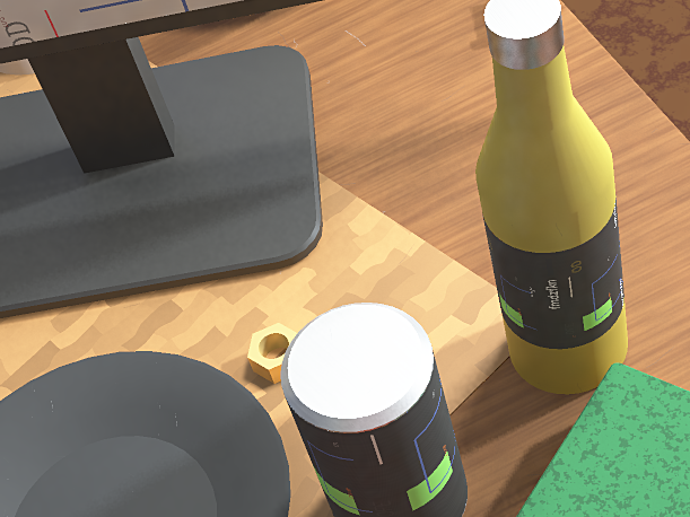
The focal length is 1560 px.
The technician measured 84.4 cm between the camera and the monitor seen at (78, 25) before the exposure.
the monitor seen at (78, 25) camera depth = 84.4 cm
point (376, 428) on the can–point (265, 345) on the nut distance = 19.3 cm
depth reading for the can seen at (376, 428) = 66.6 cm
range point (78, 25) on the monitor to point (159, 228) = 13.2 cm
